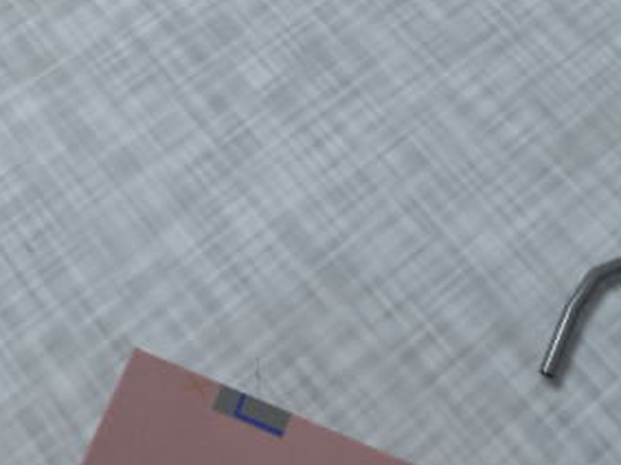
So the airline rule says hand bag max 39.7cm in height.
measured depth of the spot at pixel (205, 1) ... 28.1cm
